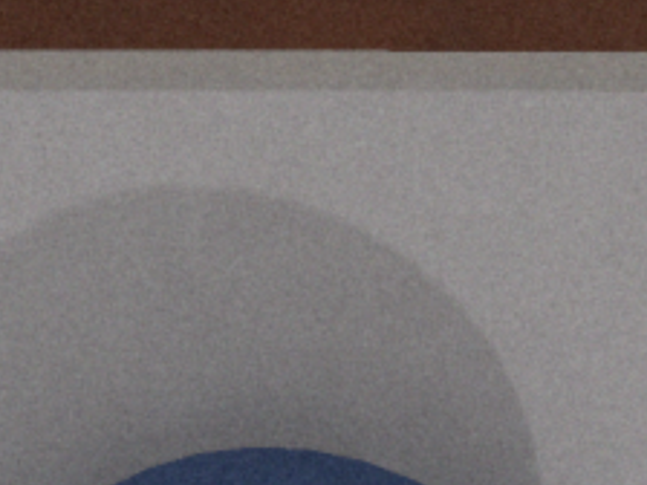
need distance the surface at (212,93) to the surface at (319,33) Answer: 0.743m
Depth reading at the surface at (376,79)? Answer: 0.182m
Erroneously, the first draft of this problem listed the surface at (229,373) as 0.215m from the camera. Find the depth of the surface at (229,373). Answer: 0.196m
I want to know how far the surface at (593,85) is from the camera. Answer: 0.178m
